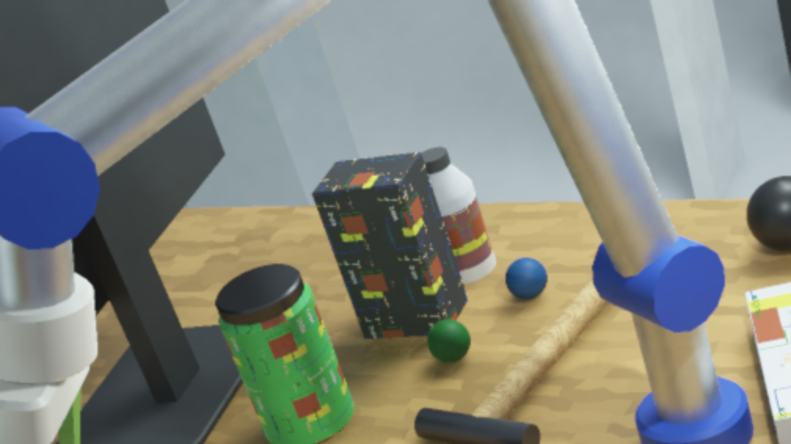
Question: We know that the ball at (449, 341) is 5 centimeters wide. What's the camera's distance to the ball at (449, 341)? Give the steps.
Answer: True span ~ 5.0 cm (your figure)
Edges: (427, 341), (470, 341)
Apparent span = 470 - 427 = 43 px
Focal length ~ 1580 px
Distance = focal length * true span / apparent span = 1580 * 5.0 / 43 = 183.7 cm
